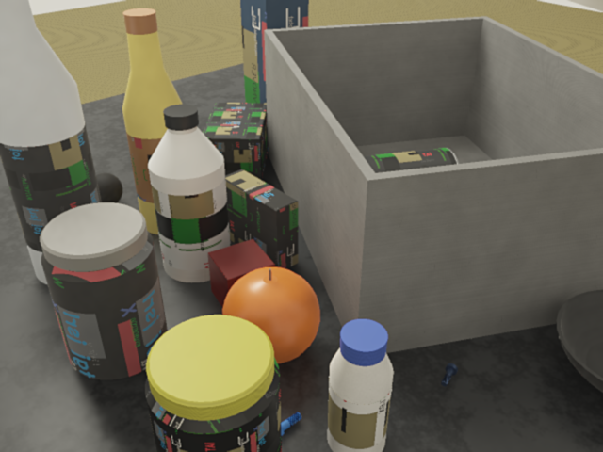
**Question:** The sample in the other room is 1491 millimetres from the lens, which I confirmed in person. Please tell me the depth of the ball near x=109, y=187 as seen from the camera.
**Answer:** 689 millimetres

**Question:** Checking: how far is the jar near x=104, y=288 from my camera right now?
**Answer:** 428 millimetres

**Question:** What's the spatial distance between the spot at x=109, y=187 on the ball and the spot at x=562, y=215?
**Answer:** 481 millimetres

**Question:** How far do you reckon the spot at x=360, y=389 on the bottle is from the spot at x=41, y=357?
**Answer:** 285 millimetres

